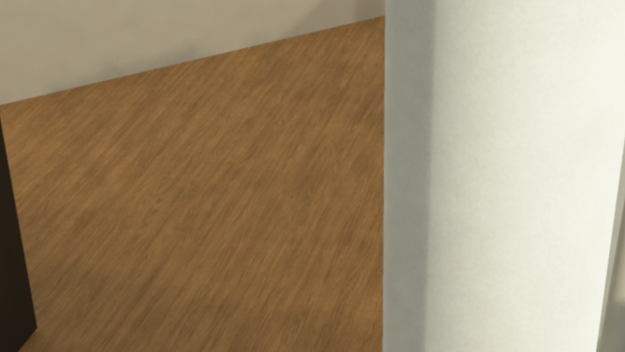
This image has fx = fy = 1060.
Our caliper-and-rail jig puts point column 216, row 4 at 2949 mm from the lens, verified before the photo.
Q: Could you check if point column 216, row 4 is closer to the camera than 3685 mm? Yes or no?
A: yes
